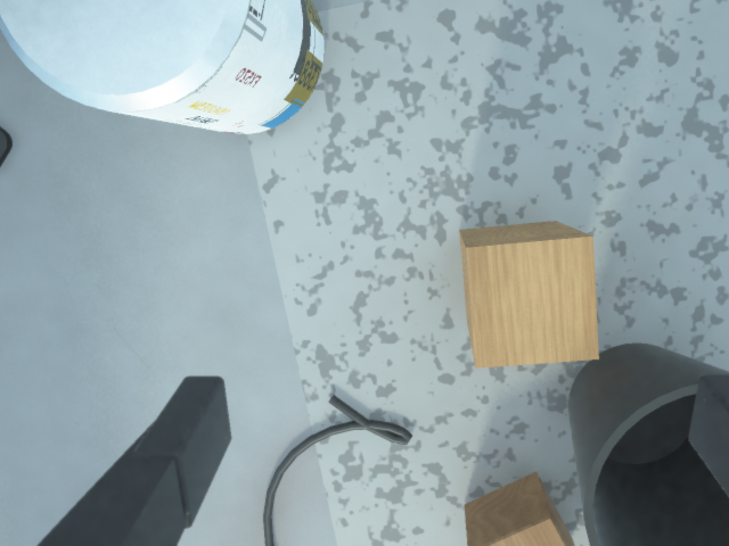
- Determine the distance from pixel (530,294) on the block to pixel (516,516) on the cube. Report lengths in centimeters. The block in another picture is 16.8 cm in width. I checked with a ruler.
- approximately 11.3 cm
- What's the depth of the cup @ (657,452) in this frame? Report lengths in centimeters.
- approximately 27.2 cm
